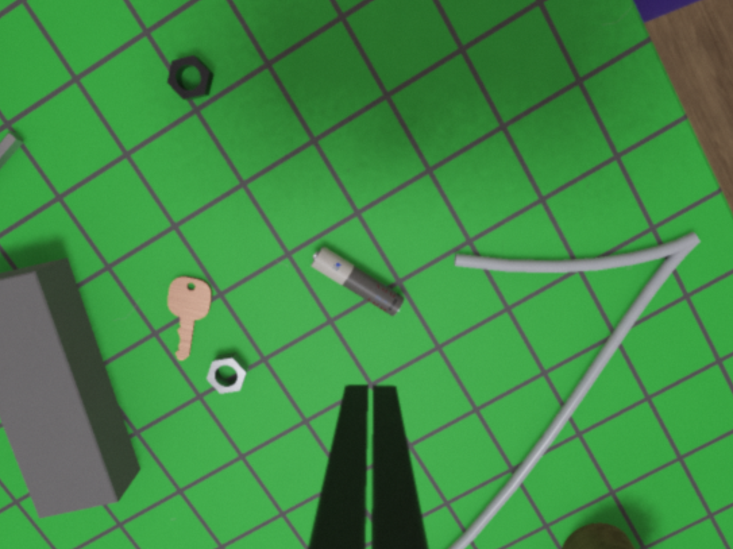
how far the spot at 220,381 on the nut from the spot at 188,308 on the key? Close to 1.5 inches.
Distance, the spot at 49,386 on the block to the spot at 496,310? Approximately 7.9 inches.
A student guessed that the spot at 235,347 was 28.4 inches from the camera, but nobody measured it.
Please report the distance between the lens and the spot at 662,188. About 11 inches.
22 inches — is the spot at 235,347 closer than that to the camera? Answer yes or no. Yes
